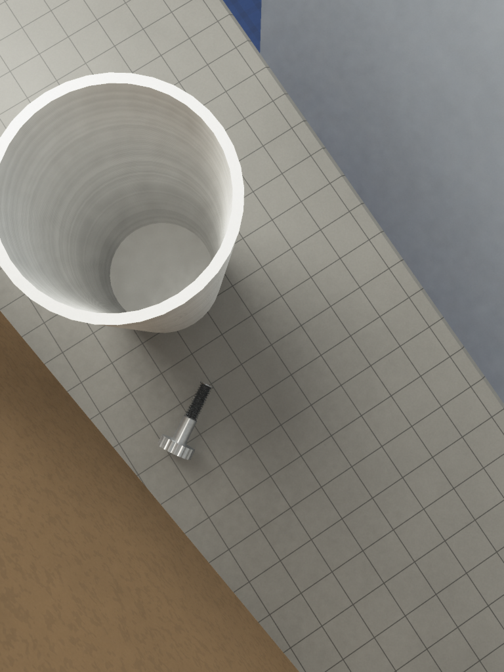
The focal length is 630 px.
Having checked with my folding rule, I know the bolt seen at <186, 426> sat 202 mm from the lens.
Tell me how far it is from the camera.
The depth is 202 mm.

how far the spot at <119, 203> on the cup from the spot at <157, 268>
I get 28 mm.

